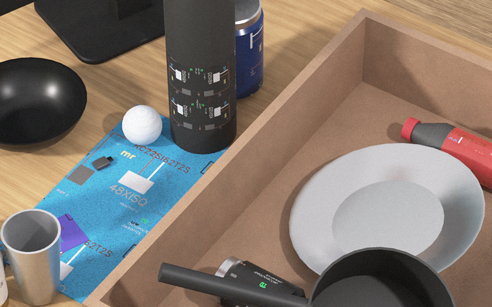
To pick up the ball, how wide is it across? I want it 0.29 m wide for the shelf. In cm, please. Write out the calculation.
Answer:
Distance ≈ 217.5 cm
Opposite edges: (122, 125), (162, 125)
Size in pixels = 162 - 122 = 40 px
Focal length ≈ 1680 px
Actual size = distance * size in pixels / focal length = 217.5 * 40 / 1680 = 5.2 cm
